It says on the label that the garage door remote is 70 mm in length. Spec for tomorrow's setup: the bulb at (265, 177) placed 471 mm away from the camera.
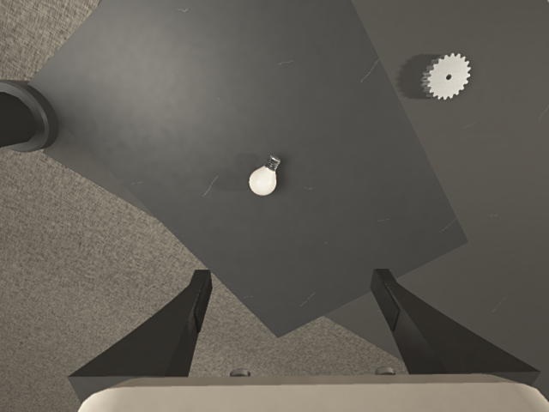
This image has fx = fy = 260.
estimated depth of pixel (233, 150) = 371 mm
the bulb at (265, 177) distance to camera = 352 mm
